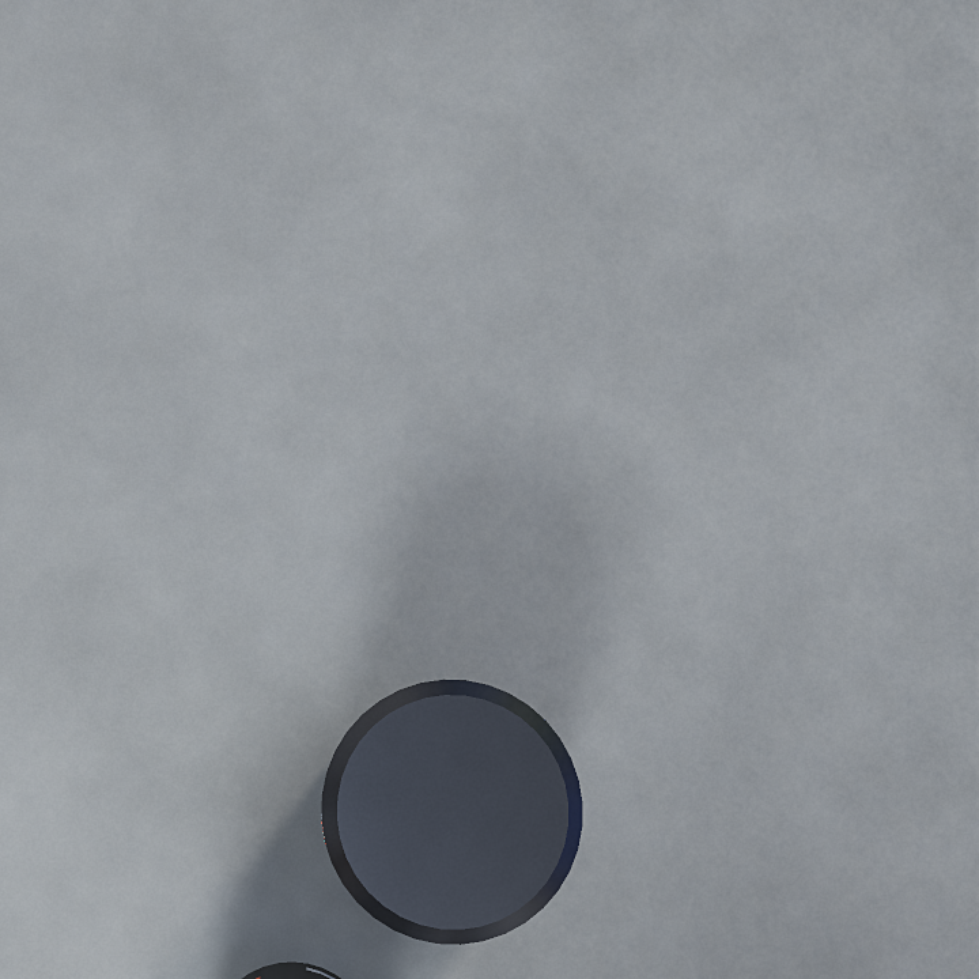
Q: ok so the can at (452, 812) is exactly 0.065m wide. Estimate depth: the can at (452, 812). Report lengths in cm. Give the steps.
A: Real span ≈ 6.5 cm, as given
Opposite edges: (321, 812), (581, 812)
Apparent span = 581 - 321 = 260 px
Focal length ≈ 1860 px
Distance = focal length × real span / apparent span = 1860 × 6.5 / 260 = 46.5 cm
